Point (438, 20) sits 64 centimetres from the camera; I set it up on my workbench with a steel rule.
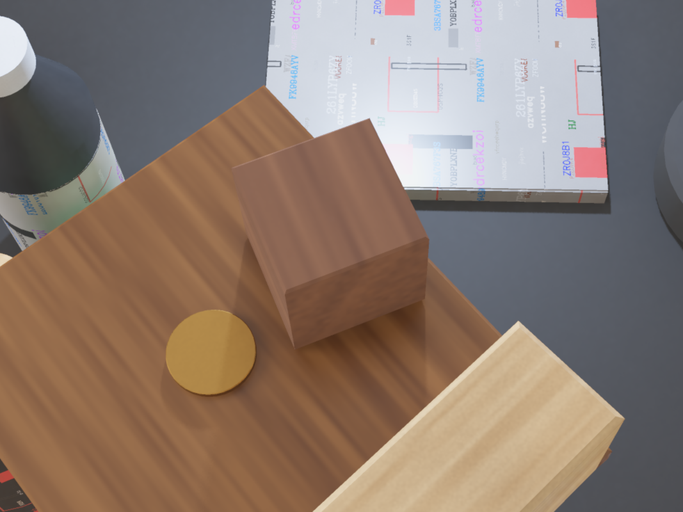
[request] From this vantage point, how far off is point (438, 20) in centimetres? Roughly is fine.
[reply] 64 centimetres.
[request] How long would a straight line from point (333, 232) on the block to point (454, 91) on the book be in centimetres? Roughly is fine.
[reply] 39 centimetres
